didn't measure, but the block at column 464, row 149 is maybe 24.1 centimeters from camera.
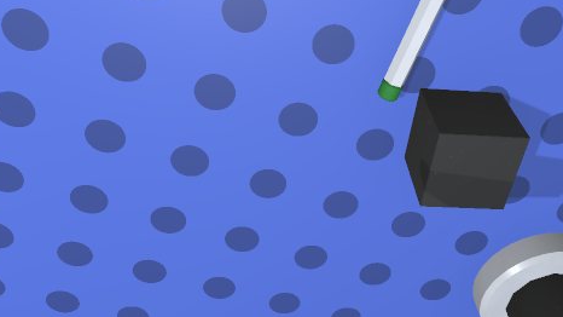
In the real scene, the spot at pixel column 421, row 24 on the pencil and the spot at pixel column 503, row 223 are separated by 15.4 centimeters, point to point.
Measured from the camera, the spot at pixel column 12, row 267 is 37.7 centimeters away.
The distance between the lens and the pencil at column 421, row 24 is 27.6 centimeters.
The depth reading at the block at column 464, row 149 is 27.6 centimeters.
